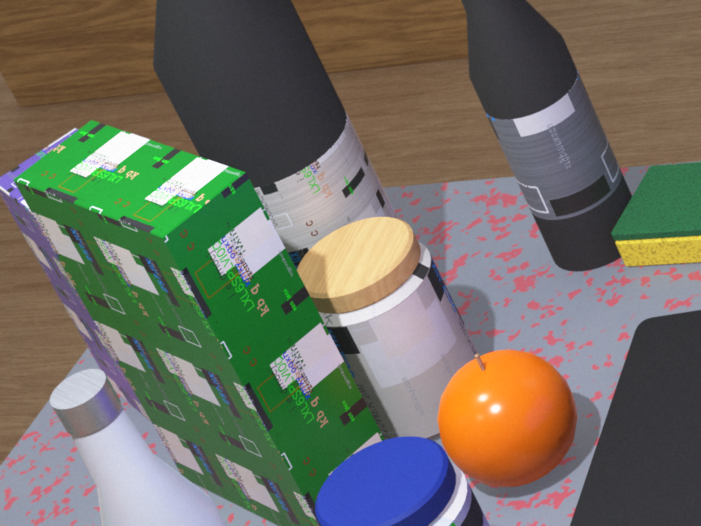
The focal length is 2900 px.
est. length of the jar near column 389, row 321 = 0.12m.
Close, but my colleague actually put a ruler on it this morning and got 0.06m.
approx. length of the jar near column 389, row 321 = 0.06m.
